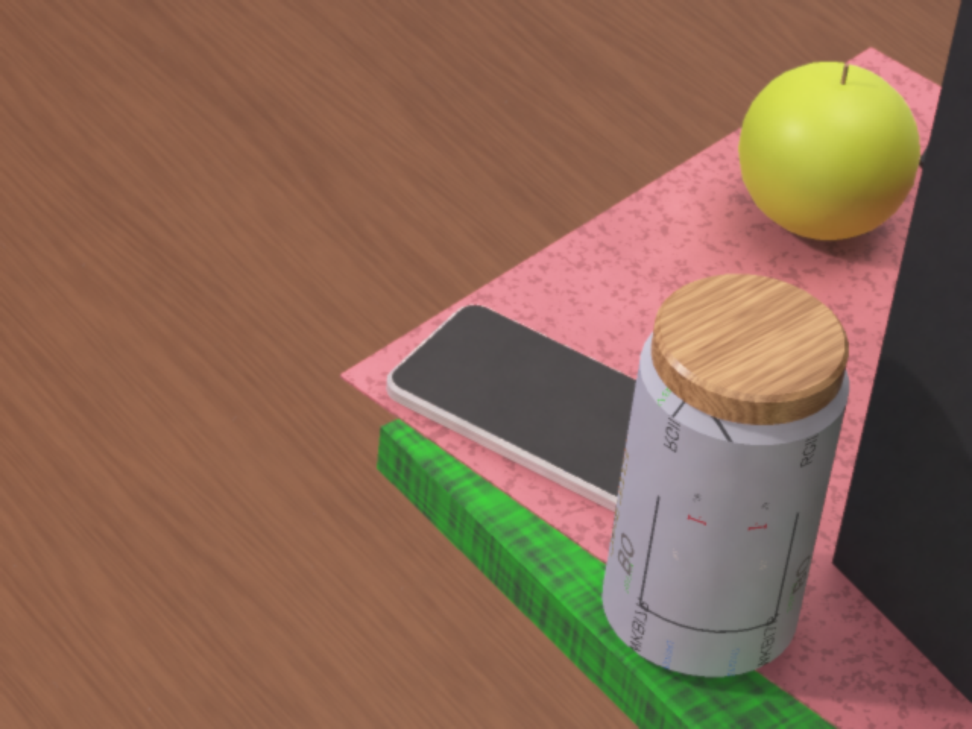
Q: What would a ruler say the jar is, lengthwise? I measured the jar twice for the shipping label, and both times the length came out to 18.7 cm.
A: 18.7 cm
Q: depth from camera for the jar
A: ~132.1 cm
